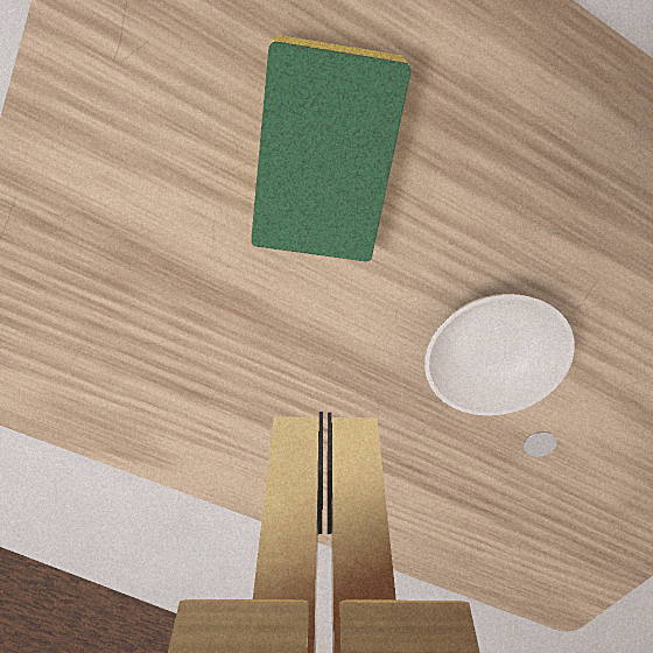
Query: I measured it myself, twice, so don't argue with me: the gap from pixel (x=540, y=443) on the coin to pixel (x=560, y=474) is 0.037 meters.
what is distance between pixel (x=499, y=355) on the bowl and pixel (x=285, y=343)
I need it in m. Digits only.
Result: 0.131
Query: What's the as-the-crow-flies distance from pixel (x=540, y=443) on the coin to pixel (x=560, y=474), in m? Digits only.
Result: 0.037
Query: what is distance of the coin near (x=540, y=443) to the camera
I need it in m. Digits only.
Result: 0.41
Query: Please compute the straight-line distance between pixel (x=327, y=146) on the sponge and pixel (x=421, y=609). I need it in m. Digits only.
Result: 0.231
